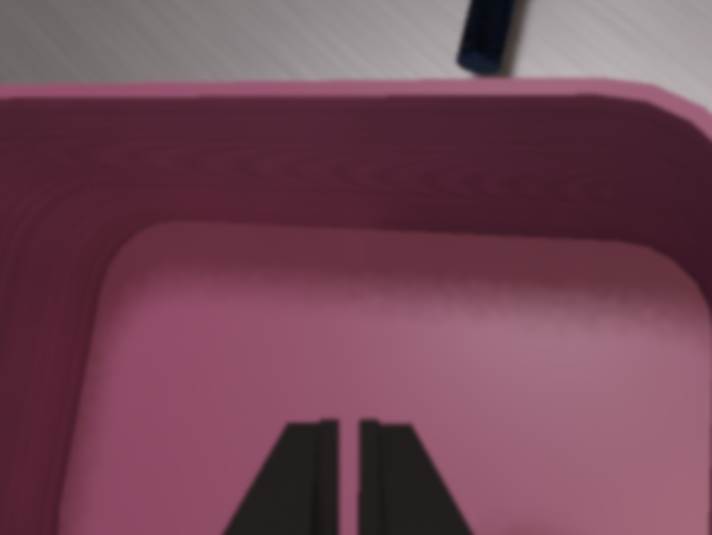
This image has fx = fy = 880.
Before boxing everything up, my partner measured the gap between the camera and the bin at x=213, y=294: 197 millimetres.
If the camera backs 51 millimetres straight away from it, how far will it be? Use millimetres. 248 millimetres
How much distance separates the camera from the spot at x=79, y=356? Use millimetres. 200 millimetres
